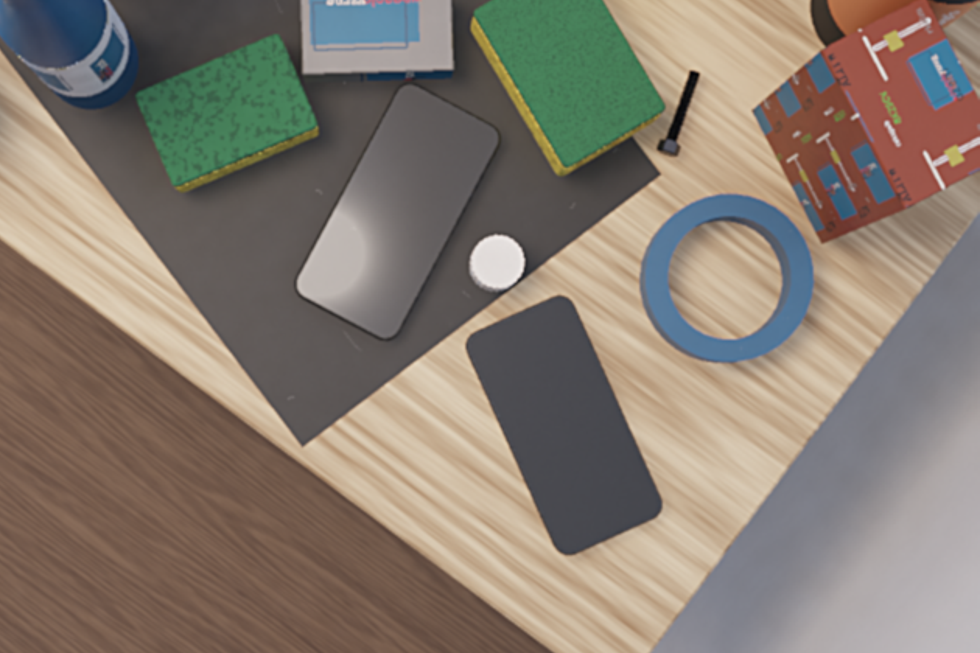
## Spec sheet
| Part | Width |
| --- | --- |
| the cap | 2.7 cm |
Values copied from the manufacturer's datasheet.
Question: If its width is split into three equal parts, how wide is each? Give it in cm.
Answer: 0.9

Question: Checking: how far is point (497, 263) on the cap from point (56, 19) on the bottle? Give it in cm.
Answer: 25.9

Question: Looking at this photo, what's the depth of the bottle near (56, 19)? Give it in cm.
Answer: 72.5

